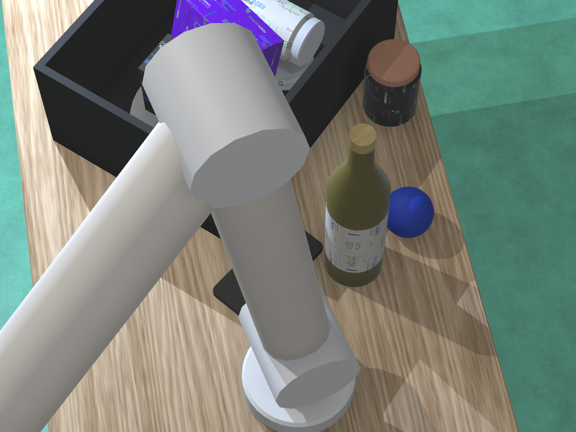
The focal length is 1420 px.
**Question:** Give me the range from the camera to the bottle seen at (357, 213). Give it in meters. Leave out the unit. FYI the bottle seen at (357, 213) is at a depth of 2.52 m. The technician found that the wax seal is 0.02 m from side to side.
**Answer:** 2.52

